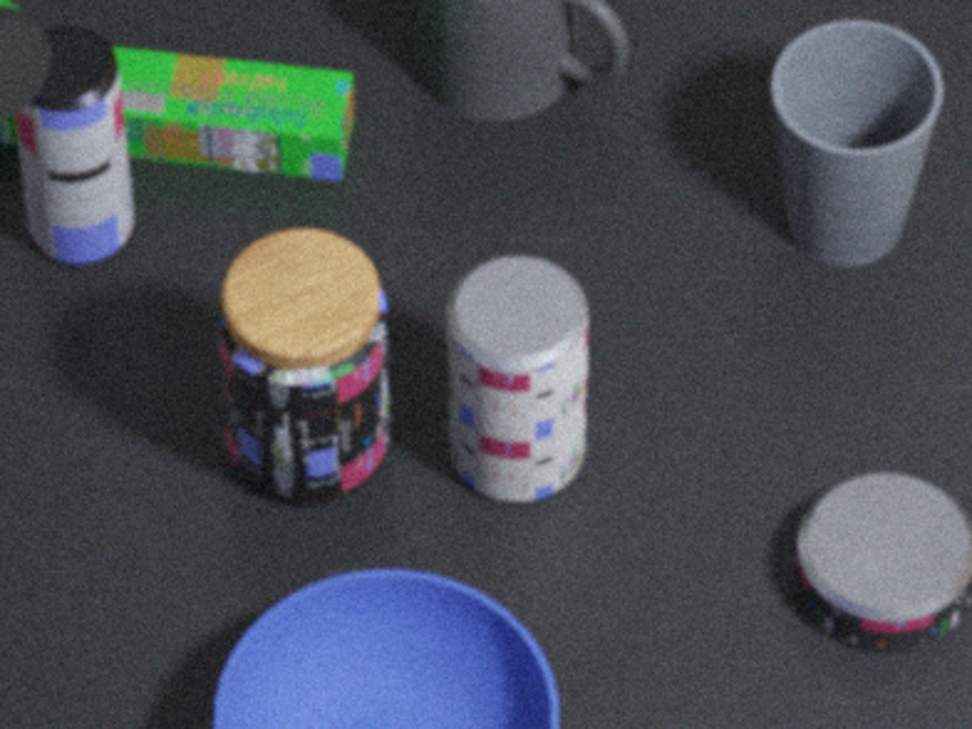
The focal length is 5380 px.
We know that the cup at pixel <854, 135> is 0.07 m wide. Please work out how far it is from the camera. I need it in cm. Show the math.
True size = 7.0 cm (your figure)
Edges: (779, 142), (928, 142)
Size in pixels = 928 - 779 = 149 px
Depth = focal length × true size / size in pixels = 5380 × 7.0 / 149 = 252.8 cm
